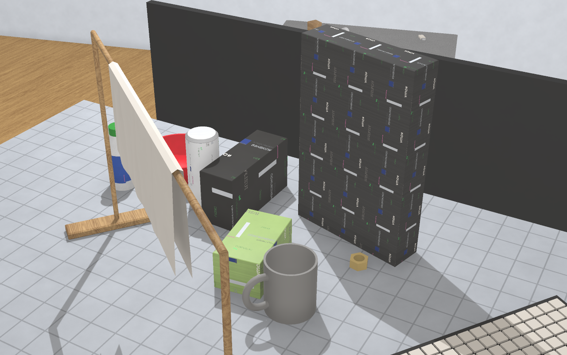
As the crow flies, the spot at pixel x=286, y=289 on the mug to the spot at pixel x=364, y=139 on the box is 24.4cm.
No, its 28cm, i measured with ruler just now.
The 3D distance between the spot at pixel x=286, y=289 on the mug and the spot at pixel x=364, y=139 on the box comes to 28cm.
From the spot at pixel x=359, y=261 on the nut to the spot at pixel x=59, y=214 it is 57.5cm.
